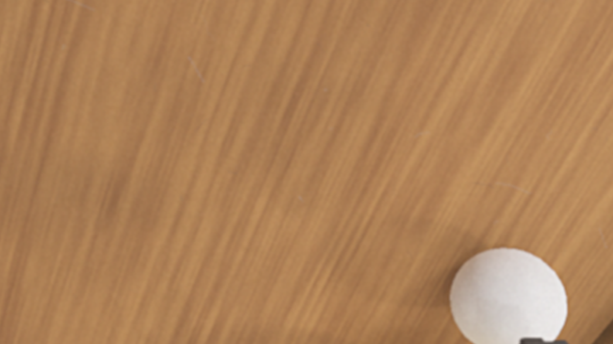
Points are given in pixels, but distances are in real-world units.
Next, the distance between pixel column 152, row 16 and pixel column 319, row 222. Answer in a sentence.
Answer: Between pixel column 152, row 16 and pixel column 319, row 222, the distance is 3.8 in.
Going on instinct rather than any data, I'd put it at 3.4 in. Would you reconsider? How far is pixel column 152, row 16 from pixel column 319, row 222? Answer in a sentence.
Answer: The vector from pixel column 152, row 16 to pixel column 319, row 222 has a length of 3.8 in.
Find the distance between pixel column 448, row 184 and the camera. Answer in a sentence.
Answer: Seen from the camera, pixel column 448, row 184 lies at a depth of 8 in.
